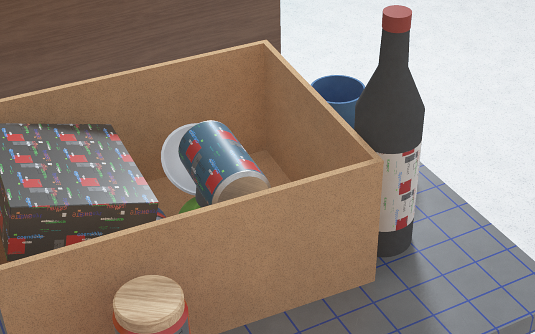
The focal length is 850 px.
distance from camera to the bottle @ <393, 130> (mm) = 909
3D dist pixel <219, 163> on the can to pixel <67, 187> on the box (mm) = 156
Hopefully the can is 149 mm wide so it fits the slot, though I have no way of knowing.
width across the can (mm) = 64
